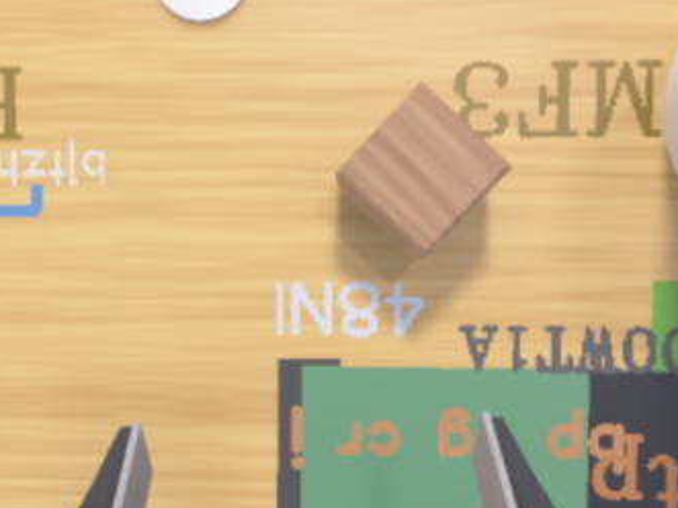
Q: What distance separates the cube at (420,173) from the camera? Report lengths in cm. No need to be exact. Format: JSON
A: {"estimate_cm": 15}
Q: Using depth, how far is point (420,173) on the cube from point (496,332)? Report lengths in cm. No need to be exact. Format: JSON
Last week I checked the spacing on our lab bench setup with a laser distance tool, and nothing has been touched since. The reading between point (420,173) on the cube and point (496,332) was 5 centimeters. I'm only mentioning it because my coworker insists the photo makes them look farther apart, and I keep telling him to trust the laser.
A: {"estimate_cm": 5}
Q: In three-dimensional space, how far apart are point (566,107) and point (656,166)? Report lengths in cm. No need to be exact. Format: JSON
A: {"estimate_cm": 3}
